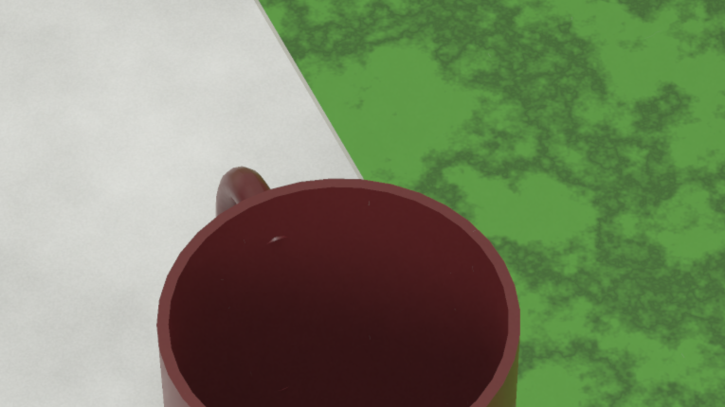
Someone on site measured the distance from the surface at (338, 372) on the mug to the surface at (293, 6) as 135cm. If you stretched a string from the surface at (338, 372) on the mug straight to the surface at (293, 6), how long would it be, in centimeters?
135cm

